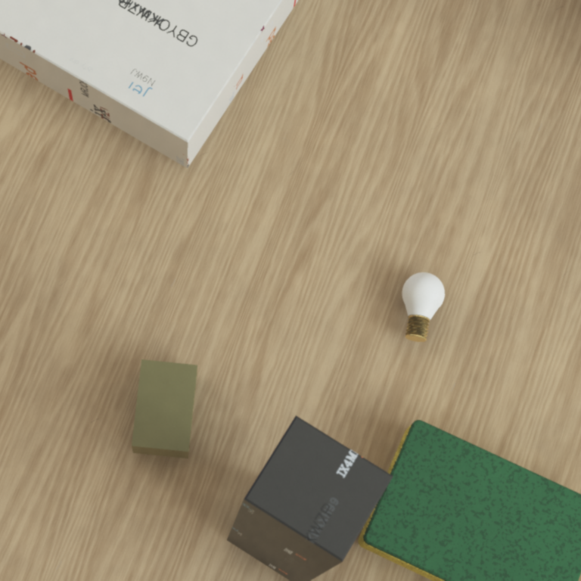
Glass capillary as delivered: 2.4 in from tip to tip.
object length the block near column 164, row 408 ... 1.9 in
